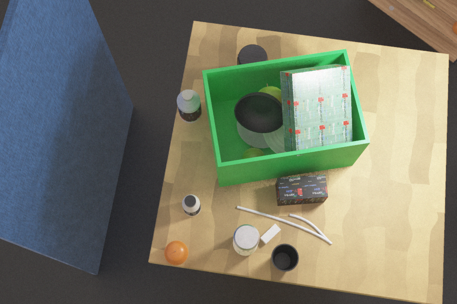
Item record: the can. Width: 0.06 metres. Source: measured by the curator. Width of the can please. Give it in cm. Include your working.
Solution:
Actual size = 6.0 cm (your figure)
Answer: 6.0 cm
